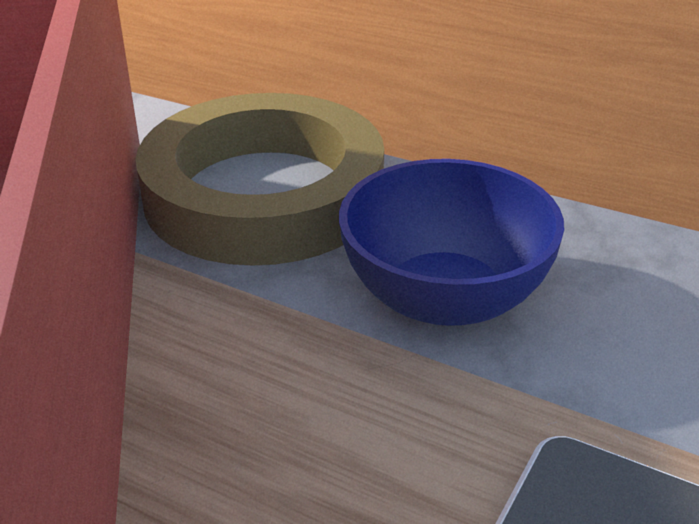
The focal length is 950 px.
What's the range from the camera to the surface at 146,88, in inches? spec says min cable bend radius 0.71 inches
31.5
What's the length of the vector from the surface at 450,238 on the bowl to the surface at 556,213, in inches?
2.1
